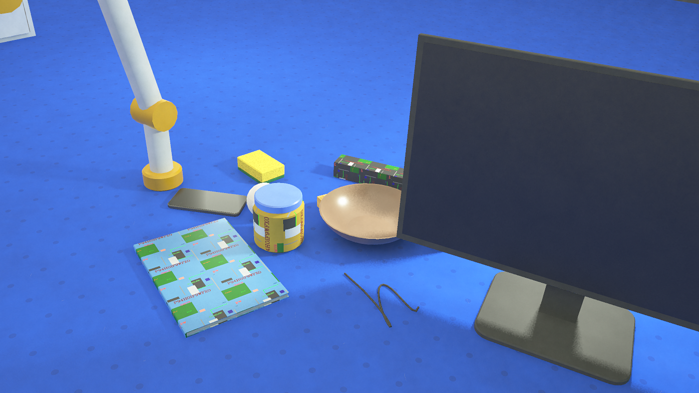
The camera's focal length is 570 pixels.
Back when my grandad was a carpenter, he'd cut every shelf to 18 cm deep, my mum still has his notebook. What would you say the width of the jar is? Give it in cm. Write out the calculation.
Distance: about 97.0 cm
Edges: (253, 217), (303, 217)
Size in the image = 303 - 253 = 50 px
Actual size = distance * size in the image / focal length = 97.0 * 50 / 570 = 8.5 cm
